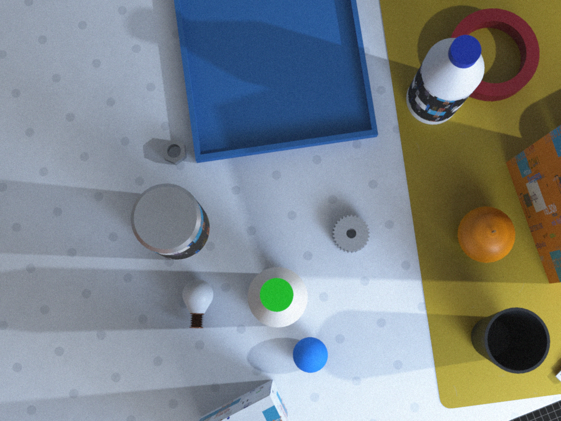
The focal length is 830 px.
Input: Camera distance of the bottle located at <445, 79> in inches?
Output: ~33.3 inches
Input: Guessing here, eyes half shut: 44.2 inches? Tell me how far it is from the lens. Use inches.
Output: ~33.3 inches
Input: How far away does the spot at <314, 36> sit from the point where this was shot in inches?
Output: ~39.4 inches
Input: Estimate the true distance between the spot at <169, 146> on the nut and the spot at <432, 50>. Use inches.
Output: ~12.8 inches
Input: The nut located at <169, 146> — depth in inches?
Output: ~38.5 inches
